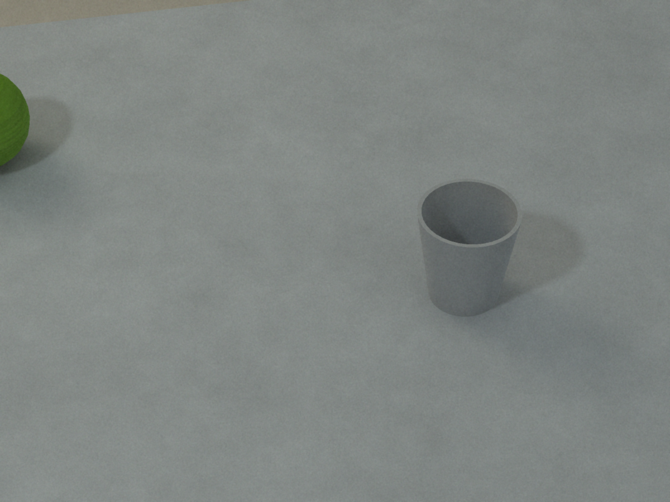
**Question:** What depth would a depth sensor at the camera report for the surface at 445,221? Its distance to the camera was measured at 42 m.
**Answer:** It looks closer to 41.9 inches, so I'd double-check that 42 m.

